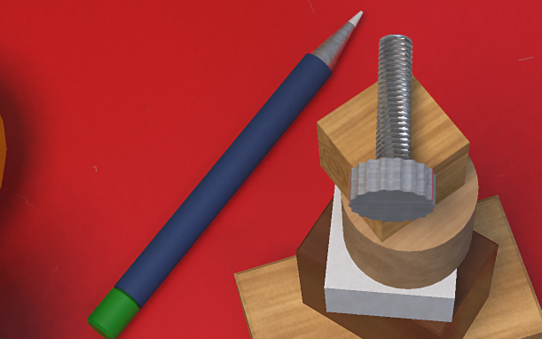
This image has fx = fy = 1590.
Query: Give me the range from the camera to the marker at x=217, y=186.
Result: 53.2 cm
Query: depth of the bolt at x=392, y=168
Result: 34.4 cm
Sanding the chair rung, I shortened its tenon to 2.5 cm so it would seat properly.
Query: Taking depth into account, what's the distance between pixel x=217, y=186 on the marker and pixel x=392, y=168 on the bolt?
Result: 19.3 cm
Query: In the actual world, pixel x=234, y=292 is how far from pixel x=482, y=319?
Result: 9.4 cm
